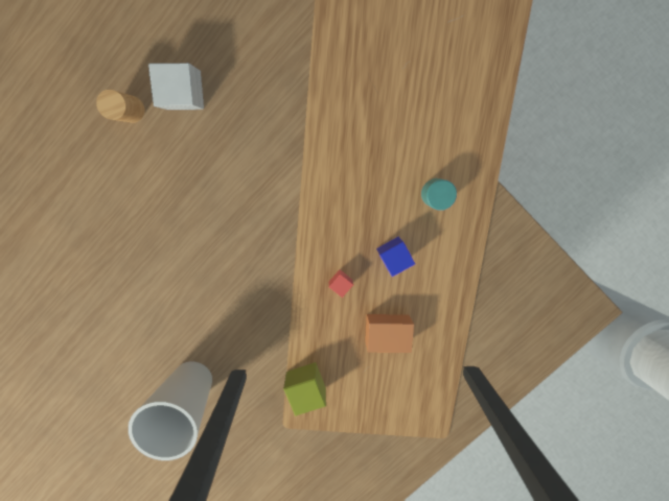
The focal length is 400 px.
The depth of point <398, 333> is 17.1 in.
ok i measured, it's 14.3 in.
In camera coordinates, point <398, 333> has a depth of 14.3 in.
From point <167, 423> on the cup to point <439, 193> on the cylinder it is 12.4 in.
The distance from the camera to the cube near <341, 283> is 14 in.
